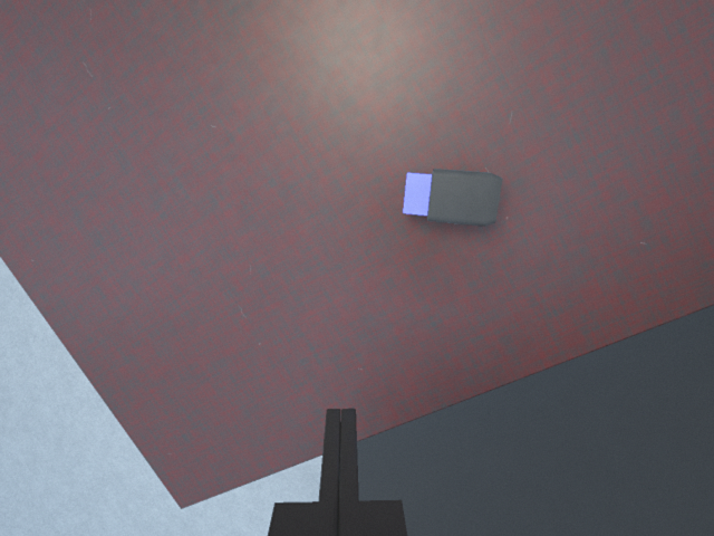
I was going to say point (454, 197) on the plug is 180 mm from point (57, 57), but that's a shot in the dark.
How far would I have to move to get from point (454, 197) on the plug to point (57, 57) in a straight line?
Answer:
280 mm
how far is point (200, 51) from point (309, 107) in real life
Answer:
78 mm
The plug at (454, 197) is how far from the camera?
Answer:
223 mm
